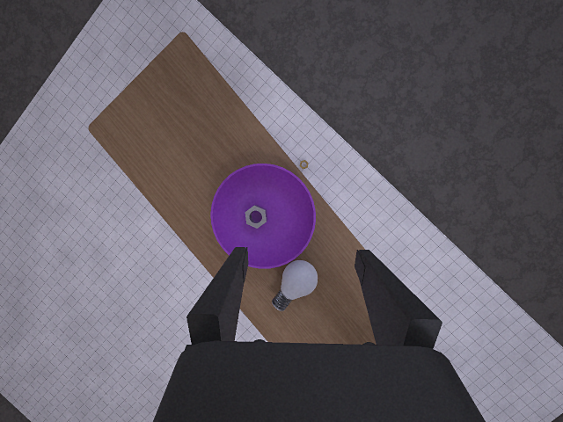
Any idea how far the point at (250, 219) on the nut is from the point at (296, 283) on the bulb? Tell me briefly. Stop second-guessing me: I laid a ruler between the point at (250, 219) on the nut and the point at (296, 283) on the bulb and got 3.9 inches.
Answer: 3.9 inches
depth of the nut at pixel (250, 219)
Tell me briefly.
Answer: Depth: 13.7 inches.
